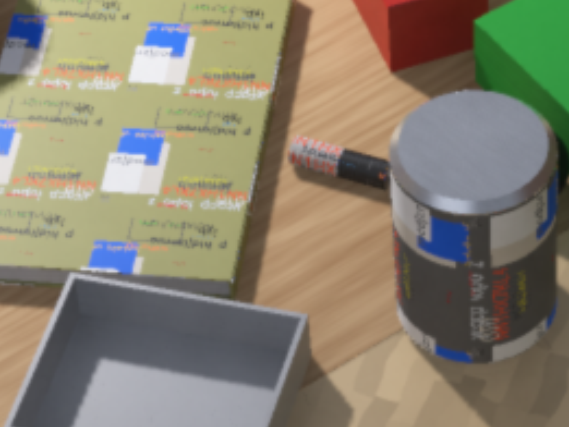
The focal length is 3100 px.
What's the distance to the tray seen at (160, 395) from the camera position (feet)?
About 4.6 feet.

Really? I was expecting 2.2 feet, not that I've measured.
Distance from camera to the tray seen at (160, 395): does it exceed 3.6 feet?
Yes

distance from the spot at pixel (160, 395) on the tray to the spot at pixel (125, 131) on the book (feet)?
My estimate is 0.5 feet.

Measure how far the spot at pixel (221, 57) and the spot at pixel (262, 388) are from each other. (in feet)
approx 0.7 feet

